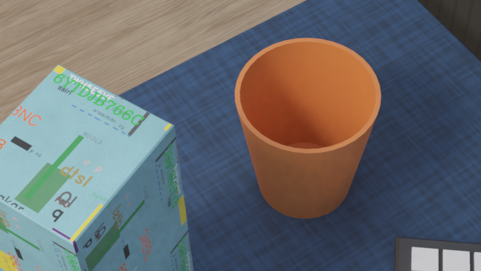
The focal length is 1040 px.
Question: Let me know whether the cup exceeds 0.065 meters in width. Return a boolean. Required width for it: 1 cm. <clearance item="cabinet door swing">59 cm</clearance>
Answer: True

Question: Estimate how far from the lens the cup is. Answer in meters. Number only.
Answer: 0.689

